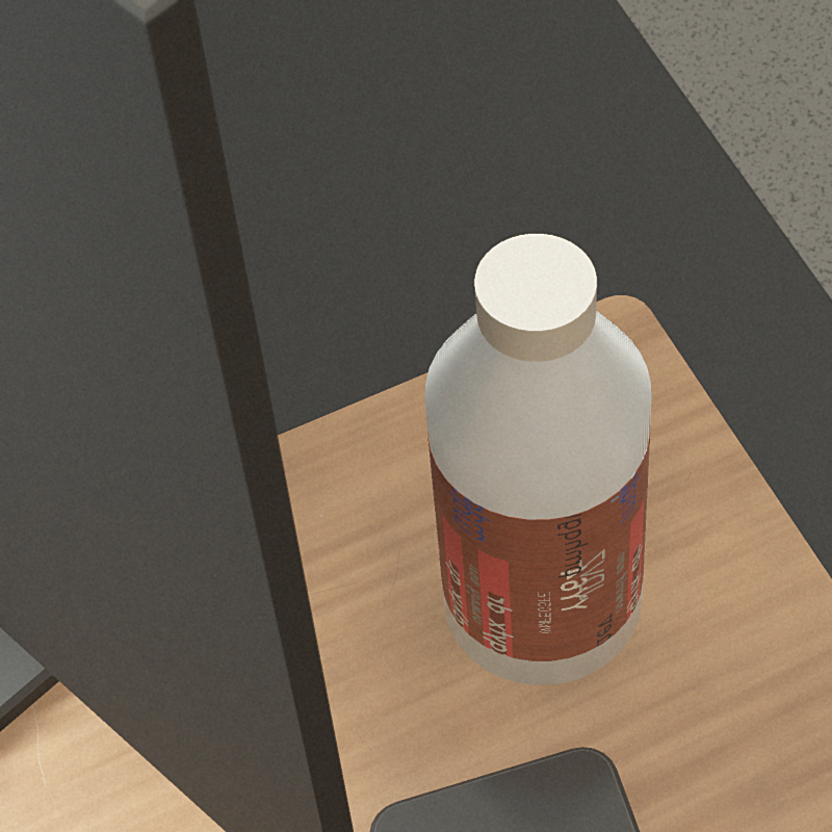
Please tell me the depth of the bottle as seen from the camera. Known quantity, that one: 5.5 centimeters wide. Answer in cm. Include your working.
Physical size ≈ 5.5 cm (given)
Endpoints: (431, 459), (648, 459)
Size in the image = 648 − 431 = 217 px
Focal length ≈ 2330 px
Depth = focal length × physical size ÷ size in the image = 2330 × 5.5 ÷ 217 = 59.1 cm
